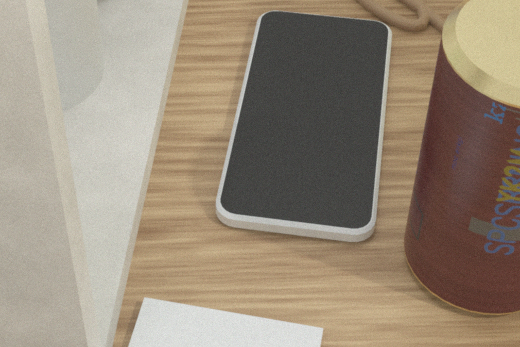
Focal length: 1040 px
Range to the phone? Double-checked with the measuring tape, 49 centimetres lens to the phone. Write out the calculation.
Depth ~ 49.0 cm (your figure)
No estimate is needed, so the answer is 49.0 cm.
